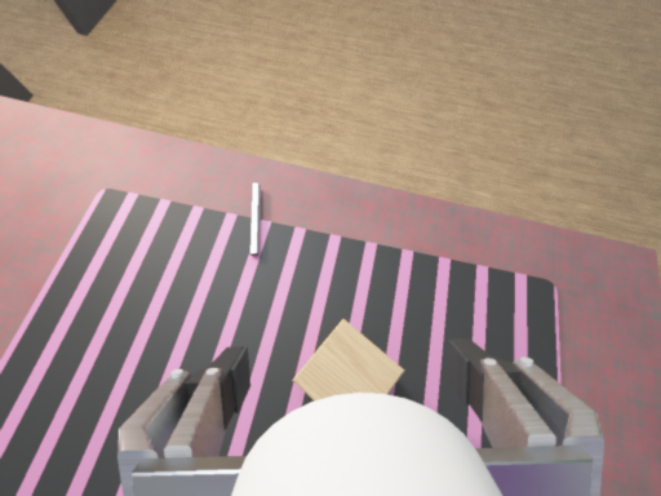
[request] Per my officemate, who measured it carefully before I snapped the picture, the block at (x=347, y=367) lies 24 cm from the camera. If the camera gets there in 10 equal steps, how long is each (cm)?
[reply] It works out to 2.4cm.
